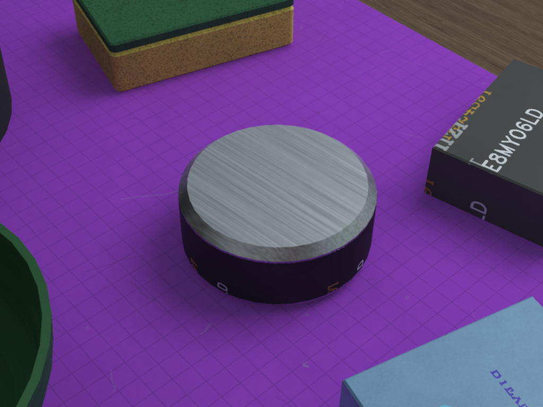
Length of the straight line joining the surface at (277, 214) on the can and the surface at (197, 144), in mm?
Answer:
101
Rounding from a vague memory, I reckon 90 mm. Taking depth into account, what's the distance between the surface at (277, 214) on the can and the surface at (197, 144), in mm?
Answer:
101
